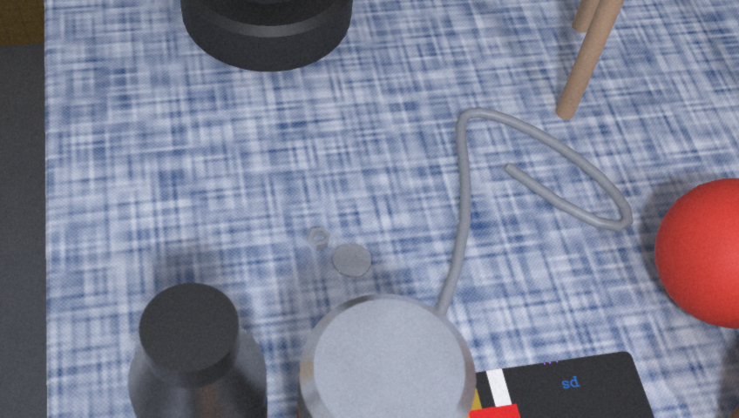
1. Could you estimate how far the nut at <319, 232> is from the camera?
44.6 cm
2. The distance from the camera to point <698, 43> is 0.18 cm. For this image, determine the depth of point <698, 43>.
That 0.18 cm doesn't fit this picture. I'd estimate 54.6 cm.
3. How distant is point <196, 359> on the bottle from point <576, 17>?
35.4 cm
